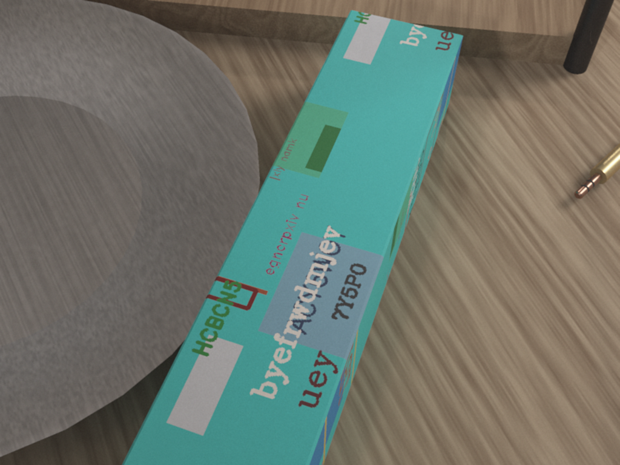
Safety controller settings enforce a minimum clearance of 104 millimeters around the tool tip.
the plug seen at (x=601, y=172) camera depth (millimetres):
290
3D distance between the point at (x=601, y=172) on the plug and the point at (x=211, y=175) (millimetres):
148
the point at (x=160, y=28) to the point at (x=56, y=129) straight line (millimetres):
60
